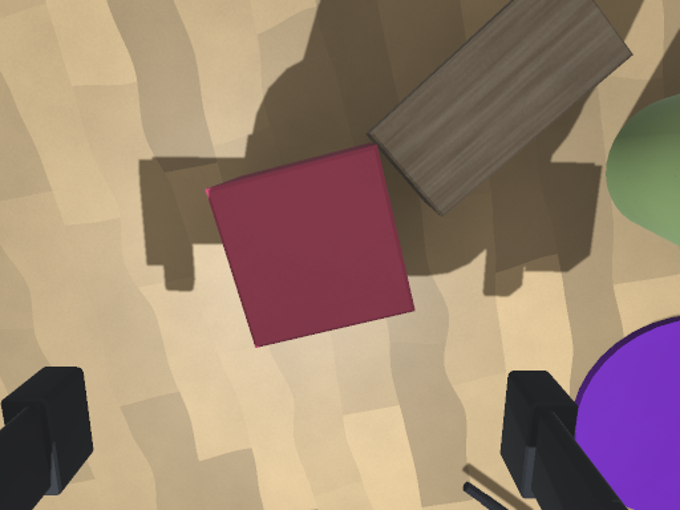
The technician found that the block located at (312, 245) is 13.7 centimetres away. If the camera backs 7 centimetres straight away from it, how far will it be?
That would be 20.7 centimetres.
